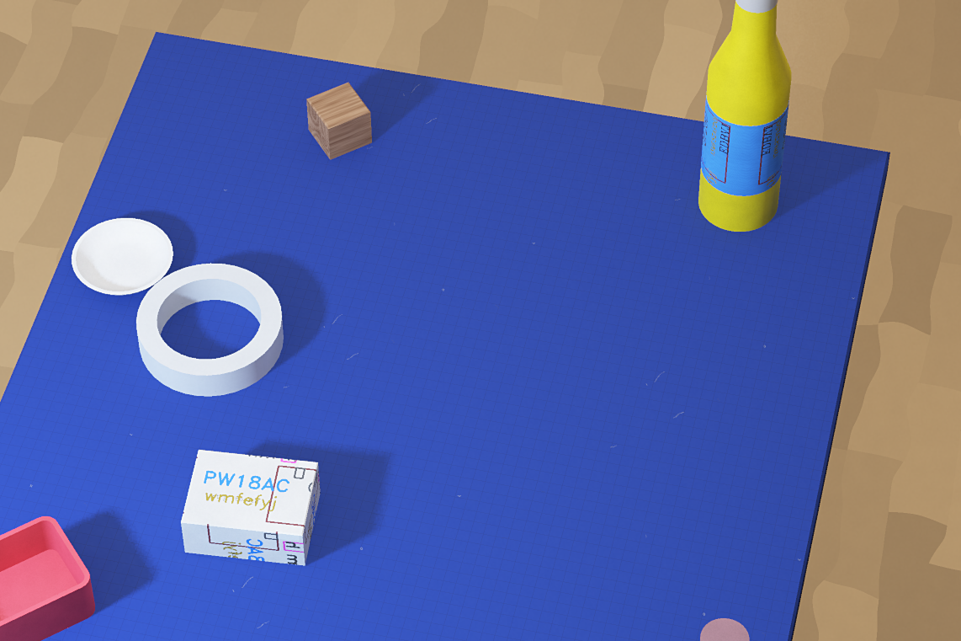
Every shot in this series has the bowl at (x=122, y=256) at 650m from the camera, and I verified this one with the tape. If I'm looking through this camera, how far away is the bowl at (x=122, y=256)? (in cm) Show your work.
650m can't be right, so I'll go by the picture.
Physical size ≈ 7.4 cm
Opposite edges: (71, 256), (172, 256)
Size in the image = 172 - 71 = 101 px
Focal length ≈ 3060 px
Distance = focal length × physical size / size in the image = 3060 × 7.4 / 101 = 224.2 cm
